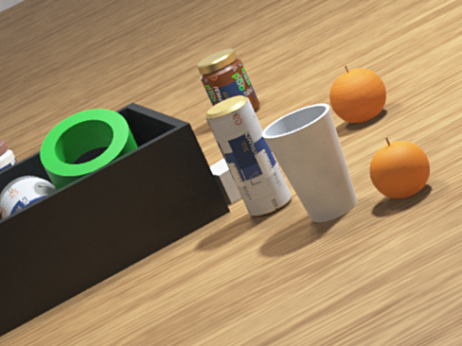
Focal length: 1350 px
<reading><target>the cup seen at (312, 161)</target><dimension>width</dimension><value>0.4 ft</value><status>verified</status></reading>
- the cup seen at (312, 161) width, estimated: 0.4 ft
